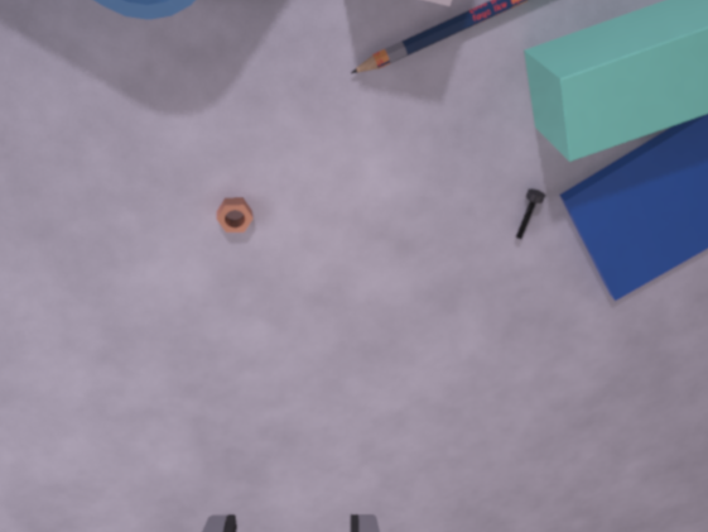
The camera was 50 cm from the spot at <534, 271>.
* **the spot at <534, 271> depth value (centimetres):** 50
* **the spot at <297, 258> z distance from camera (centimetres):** 45.8
